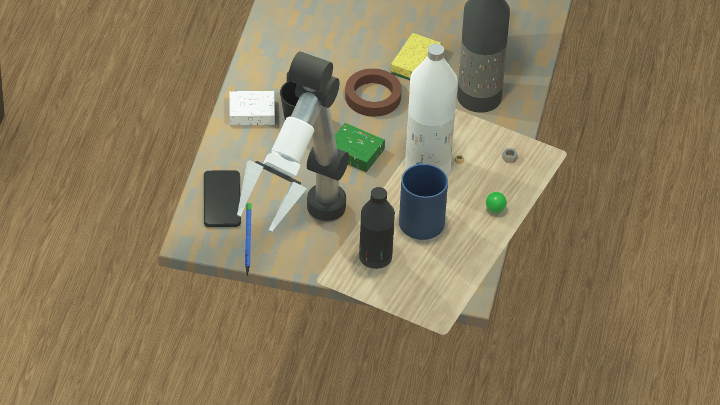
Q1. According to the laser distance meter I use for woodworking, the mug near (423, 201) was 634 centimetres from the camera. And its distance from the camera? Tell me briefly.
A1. The range from the camera to the mug near (423, 201) is 634 centimetres.

